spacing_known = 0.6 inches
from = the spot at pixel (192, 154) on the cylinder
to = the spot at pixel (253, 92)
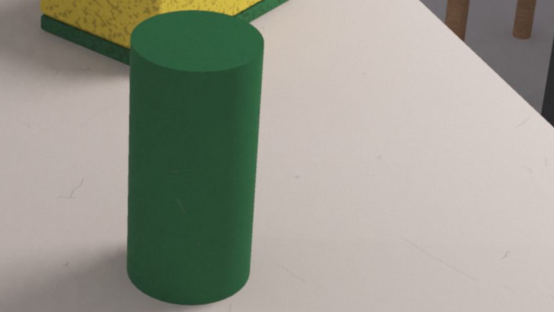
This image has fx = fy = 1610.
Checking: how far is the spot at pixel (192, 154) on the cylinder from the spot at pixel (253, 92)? 0.6 inches
